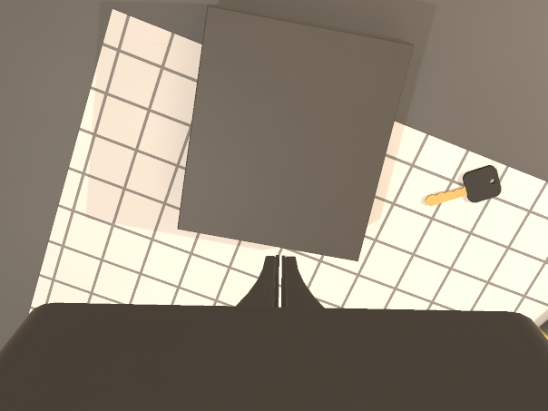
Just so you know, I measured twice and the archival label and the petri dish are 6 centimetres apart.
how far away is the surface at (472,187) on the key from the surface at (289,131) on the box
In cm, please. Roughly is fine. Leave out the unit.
16

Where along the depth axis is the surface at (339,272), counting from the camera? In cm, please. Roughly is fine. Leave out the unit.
48

